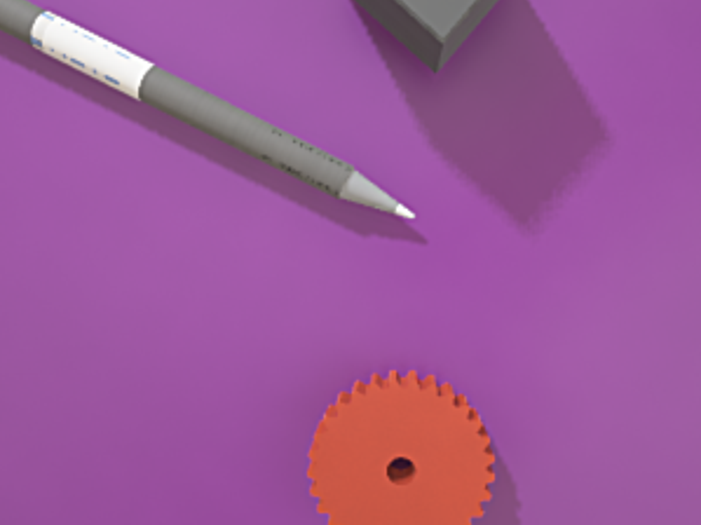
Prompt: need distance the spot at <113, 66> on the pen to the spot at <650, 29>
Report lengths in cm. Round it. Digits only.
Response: 13

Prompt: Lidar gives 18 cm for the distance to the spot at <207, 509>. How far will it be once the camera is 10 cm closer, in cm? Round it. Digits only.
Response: 8

